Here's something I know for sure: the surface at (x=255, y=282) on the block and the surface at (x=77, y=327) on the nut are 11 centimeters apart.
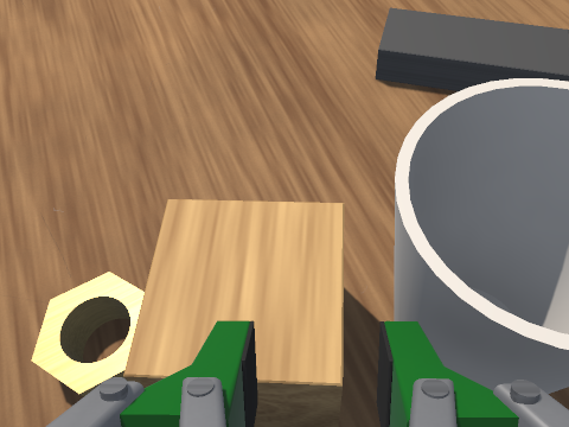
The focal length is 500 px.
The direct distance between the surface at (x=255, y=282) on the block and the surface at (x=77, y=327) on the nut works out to 11 centimeters.
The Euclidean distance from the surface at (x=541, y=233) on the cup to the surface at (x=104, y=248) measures 22 centimeters.
